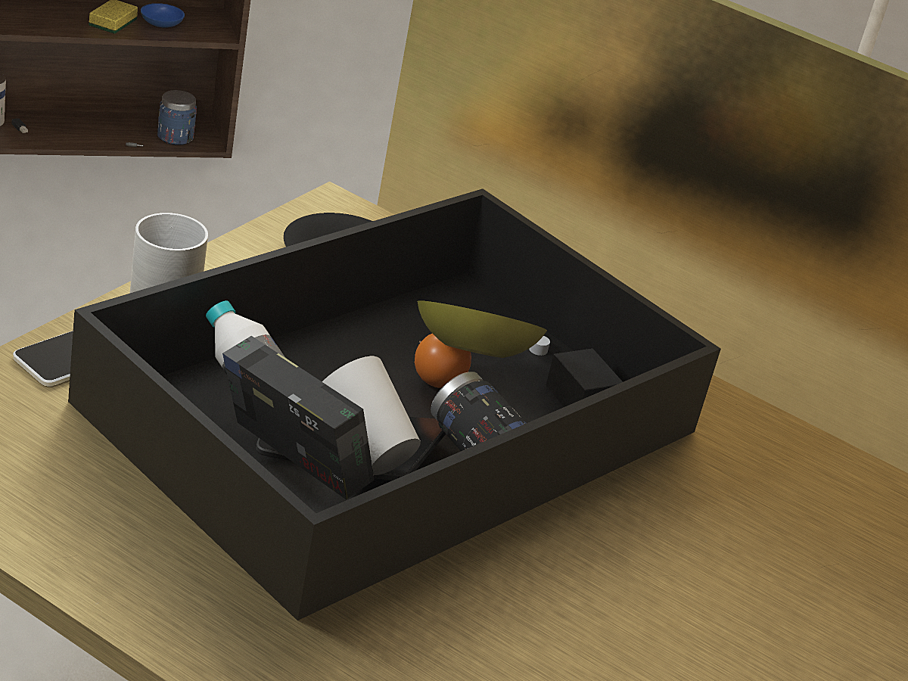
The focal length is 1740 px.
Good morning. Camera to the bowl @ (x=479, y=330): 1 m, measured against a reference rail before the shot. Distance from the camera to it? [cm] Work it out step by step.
Distance from the camera = 100.0 cm (your figure)
Answer: 100.0 cm
